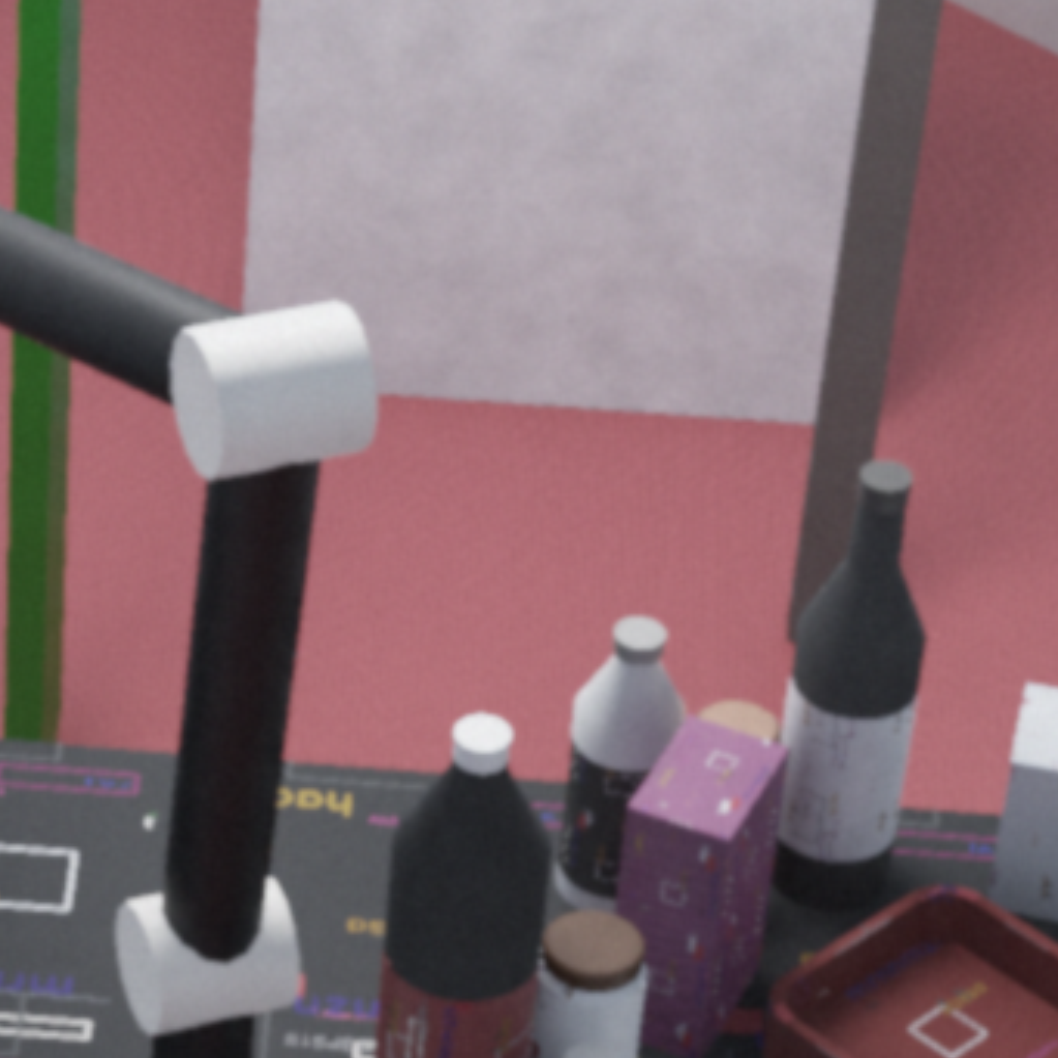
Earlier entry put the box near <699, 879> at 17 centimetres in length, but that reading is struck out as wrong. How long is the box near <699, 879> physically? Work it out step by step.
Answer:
Distance ≈ 312.0 cm
Opposite edges: (669, 1049), (717, 723)
Apparent size = √((717 - 669)² + (1049 - 723)²) = 330 px
Focal length ≈ 5340 px
Real size = distance · apparent size / focal length = 312.0 · 330 / 5340 = 19.3 cm
